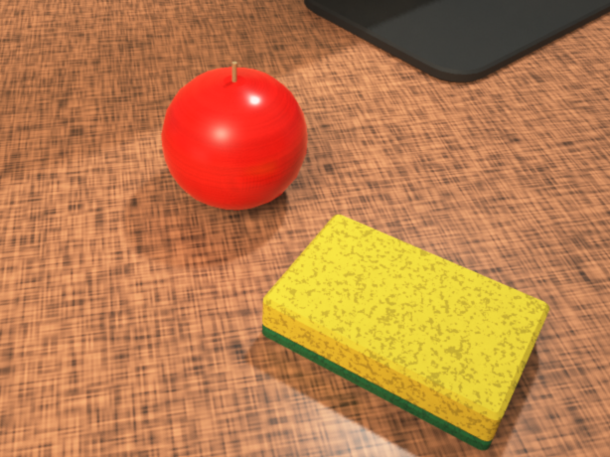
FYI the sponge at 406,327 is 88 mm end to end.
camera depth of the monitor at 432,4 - 471 mm
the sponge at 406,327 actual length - 88 mm
